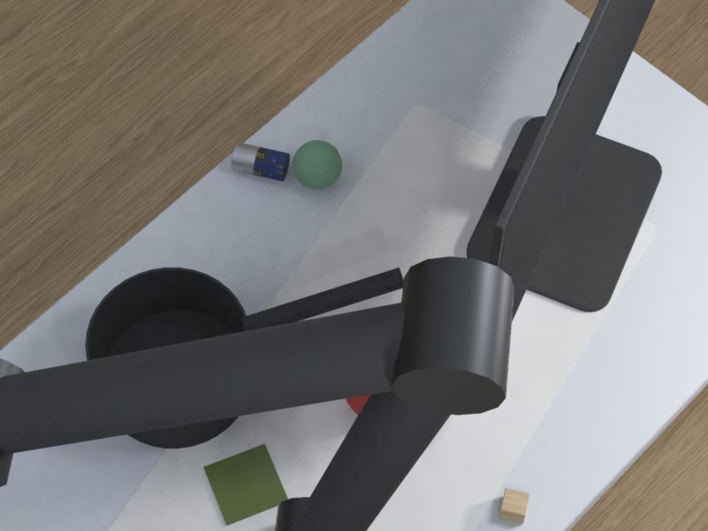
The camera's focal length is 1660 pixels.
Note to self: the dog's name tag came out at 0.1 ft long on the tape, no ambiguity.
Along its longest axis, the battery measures 0.2 ft.
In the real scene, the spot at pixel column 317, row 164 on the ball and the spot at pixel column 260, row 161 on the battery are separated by 0.2 ft, point to point.
